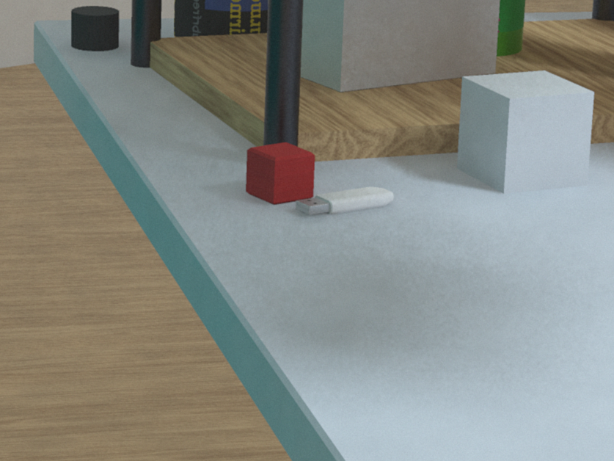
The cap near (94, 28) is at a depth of 154 centimetres.
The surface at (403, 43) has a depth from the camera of 140.9 centimetres.
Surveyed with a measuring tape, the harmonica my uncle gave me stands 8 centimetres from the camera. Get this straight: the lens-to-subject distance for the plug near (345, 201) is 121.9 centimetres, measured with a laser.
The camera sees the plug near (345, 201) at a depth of 121.9 centimetres.
